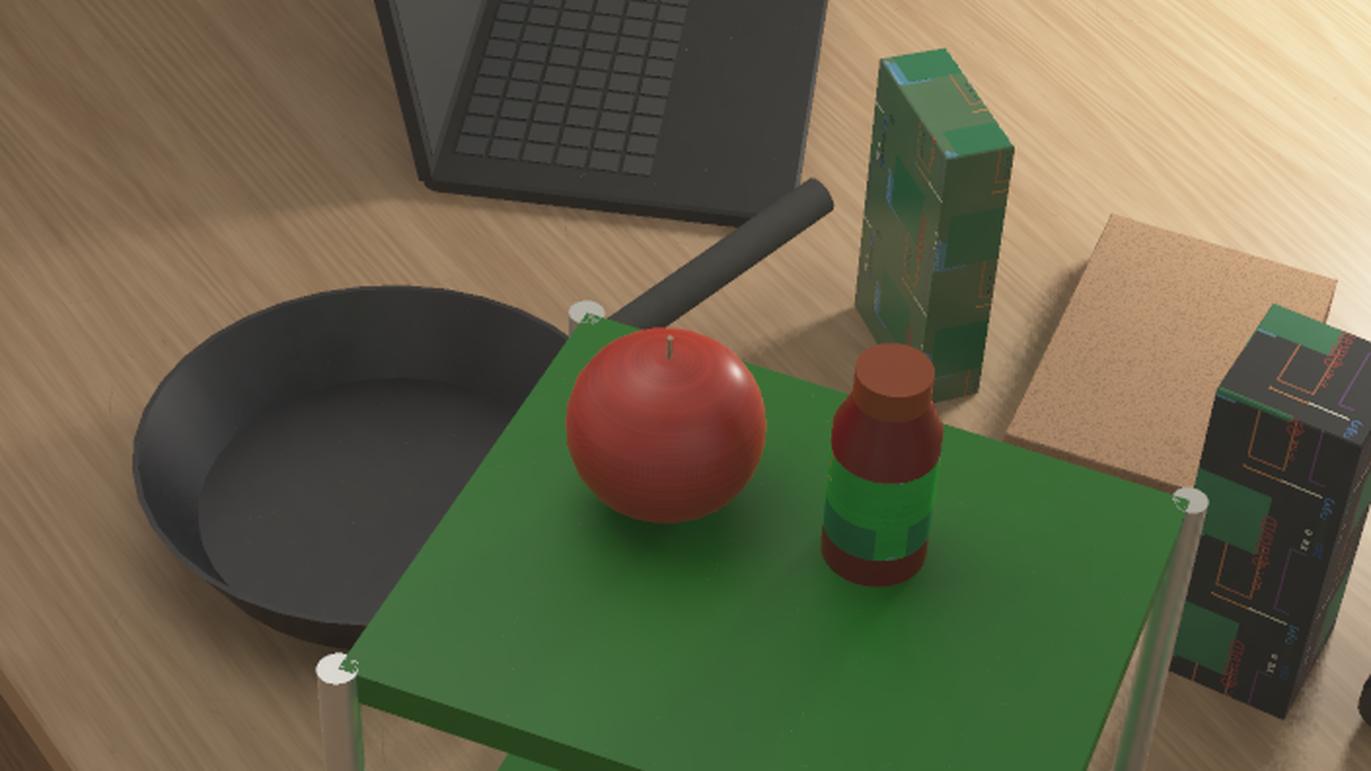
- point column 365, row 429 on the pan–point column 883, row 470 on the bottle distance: 47.4 cm.
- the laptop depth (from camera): 167.9 cm.
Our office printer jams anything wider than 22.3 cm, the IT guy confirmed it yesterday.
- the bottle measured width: 4.1 cm.
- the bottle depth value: 103.2 cm.
